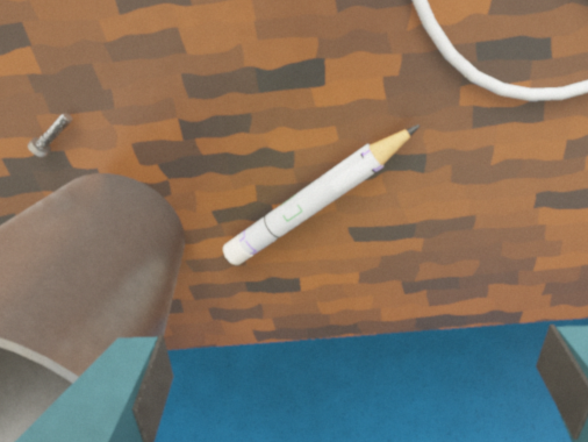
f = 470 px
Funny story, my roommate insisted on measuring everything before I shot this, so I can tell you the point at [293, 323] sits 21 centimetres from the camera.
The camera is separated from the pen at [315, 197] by 16 centimetres.
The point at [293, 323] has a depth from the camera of 21 centimetres.
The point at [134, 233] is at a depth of 15 centimetres.
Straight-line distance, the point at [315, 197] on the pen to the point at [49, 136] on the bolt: 9 centimetres.
